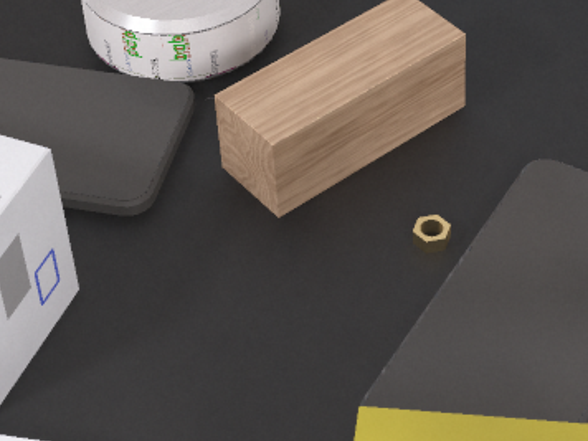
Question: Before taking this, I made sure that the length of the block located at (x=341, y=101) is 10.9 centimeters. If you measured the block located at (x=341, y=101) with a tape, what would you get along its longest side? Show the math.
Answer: Physical span = 10.9 cm (given)
So the length is 10.9 cm.
